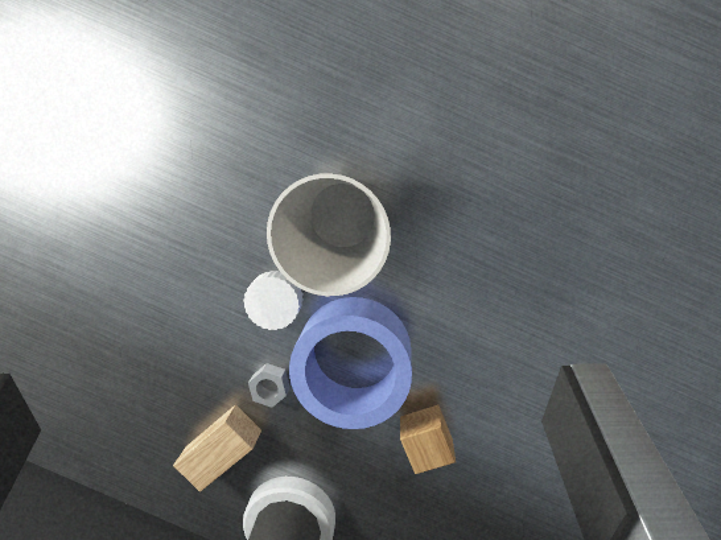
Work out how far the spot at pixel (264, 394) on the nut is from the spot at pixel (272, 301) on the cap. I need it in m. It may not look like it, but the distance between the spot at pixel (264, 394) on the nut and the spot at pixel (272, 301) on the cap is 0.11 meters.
0.11 meters.
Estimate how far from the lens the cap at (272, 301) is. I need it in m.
Approx. 0.533 meters.
